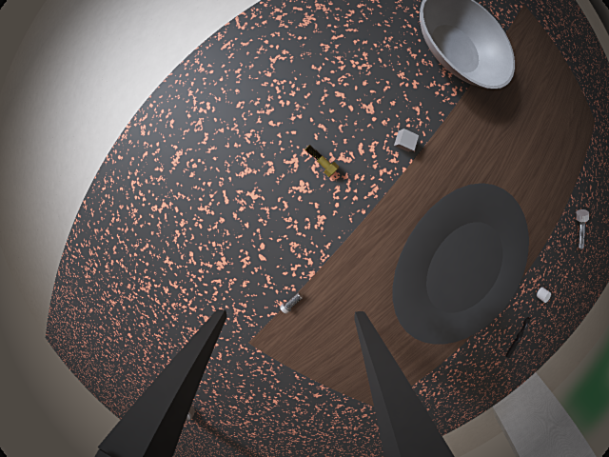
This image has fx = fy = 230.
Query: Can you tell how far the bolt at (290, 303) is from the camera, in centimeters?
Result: roughly 24.8 cm
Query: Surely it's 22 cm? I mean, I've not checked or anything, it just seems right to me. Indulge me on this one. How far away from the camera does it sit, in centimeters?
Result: roughly 24.8 cm
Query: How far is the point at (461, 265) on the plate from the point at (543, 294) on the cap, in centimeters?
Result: roughly 21.7 cm
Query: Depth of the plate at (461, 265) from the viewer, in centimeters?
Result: roughly 23.2 cm
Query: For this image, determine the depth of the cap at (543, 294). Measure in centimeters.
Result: roughly 22.6 cm
